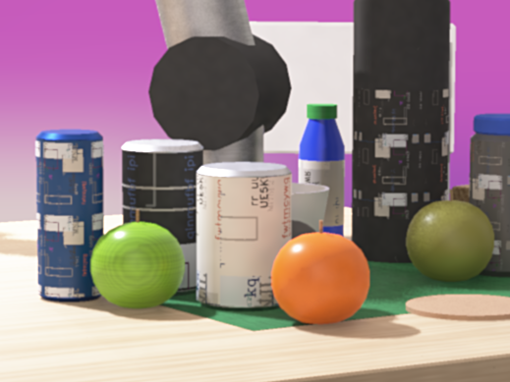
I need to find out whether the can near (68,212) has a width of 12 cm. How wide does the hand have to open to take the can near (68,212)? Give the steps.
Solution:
Depth: about 169.2 cm
Edge pixels: (36, 216), (103, 215)
Span in the image = sqrt((103 - 36)^2 + (216 - 215)^2) = 67 px
Focal length: about 2140 px
True span = depth * span in the image / focal length = 169.2 * 67 / 2140 = 5.3 cm
